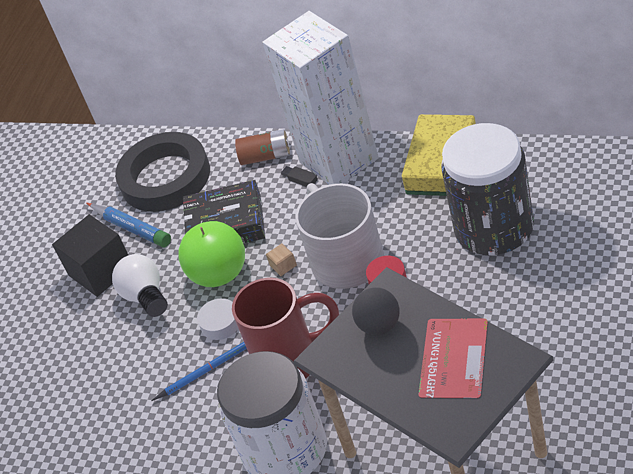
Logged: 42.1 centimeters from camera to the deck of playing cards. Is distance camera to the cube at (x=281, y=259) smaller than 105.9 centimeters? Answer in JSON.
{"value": false}
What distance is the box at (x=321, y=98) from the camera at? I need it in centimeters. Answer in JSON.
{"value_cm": 146.1}
